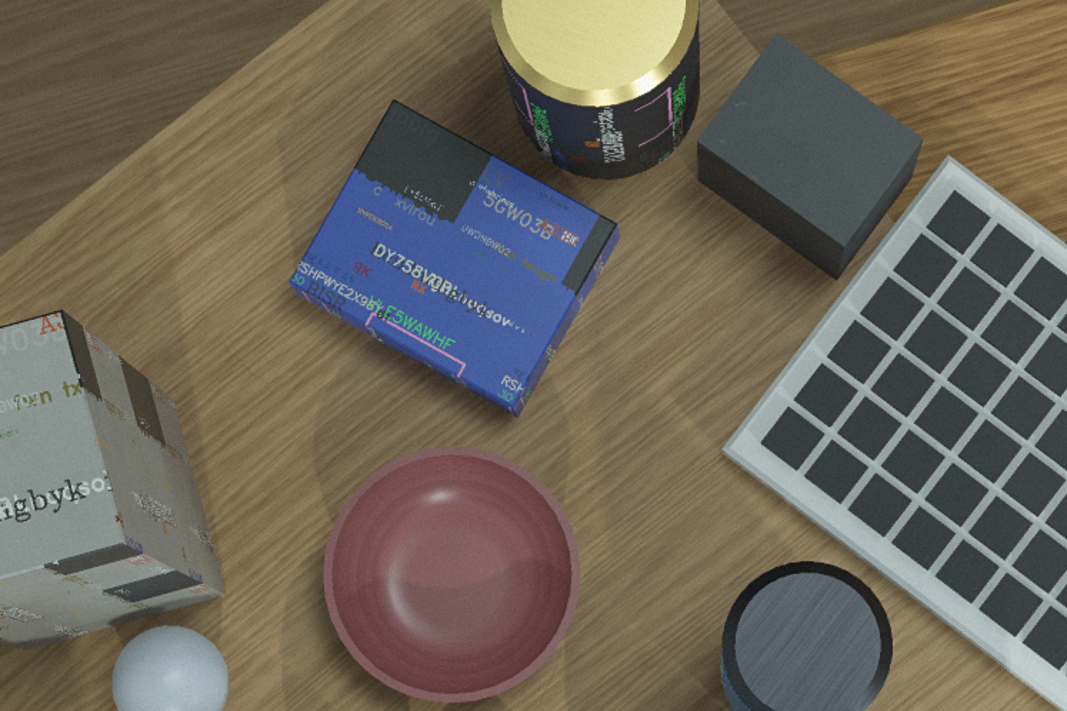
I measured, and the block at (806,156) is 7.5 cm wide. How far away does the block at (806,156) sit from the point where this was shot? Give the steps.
True size = 7.5 cm (given)
Edges: (728, 100), (884, 212)
Size in the image = √((884 − 728)² + (212 − 100)²) = 192 px
Focal length ≈ 3200 px
Depth = focal length × true size / size in the image = 3200 × 7.5 / 192 = 125.0 cm
